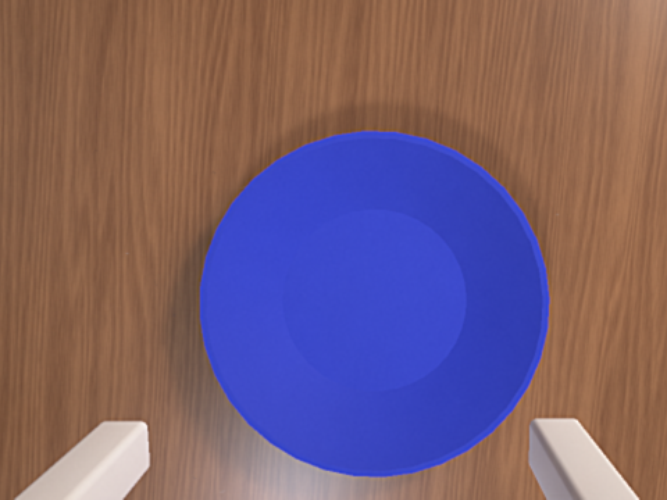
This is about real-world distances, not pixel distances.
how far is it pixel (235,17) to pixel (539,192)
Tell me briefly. 16.5 centimetres or so.
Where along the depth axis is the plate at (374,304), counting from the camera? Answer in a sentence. It's about 28.3 centimetres away.
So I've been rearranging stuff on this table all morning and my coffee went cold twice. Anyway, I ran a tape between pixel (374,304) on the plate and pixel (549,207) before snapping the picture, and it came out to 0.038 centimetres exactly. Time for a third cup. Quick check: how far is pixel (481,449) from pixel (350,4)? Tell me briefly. About 22.3 centimetres apart.
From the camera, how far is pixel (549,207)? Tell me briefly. Around 27.7 centimetres.
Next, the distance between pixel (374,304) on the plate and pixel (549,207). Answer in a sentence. I think there's been a mix-up: it looks like 9.6 centimetres, not 0.038 centimetres.
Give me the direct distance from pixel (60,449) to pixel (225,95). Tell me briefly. Around 19.2 centimetres.
